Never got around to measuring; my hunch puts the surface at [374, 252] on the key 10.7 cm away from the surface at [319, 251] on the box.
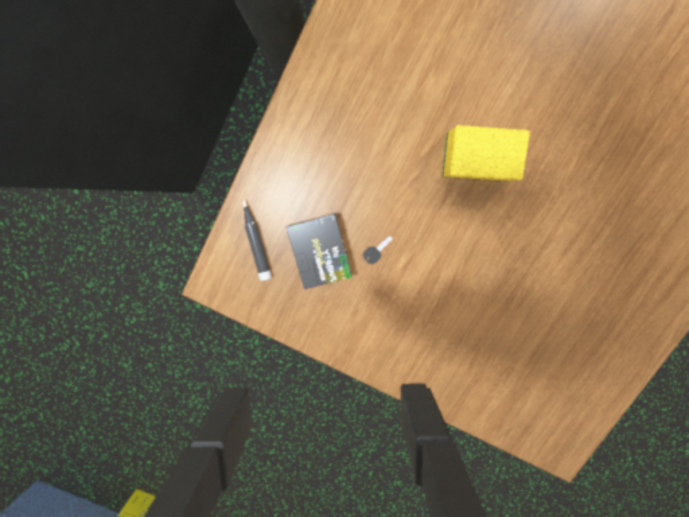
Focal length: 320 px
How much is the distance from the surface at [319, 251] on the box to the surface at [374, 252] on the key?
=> Straight line: 8.6 cm.
